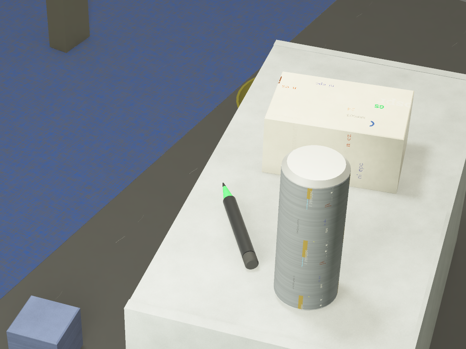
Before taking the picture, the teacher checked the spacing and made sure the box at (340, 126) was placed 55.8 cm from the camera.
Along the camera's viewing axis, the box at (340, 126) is 55.8 cm out.
